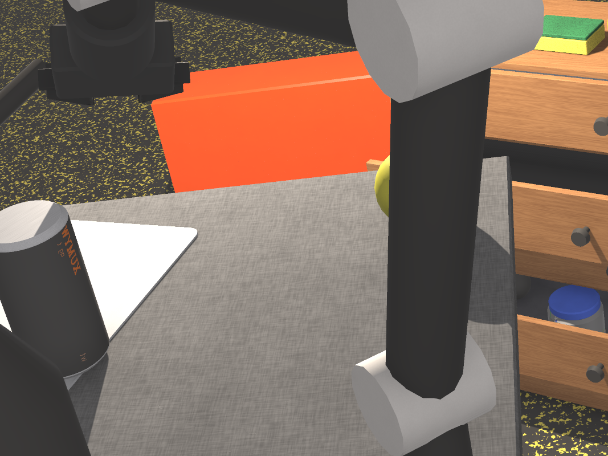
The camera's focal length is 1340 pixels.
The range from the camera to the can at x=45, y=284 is 37.4 inches.
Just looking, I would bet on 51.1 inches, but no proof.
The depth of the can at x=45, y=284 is 37.4 inches.
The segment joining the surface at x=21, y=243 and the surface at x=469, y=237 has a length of 17 inches.
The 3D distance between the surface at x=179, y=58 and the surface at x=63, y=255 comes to 7.5 inches.
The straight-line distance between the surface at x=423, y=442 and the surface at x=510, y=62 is 53.5 inches.
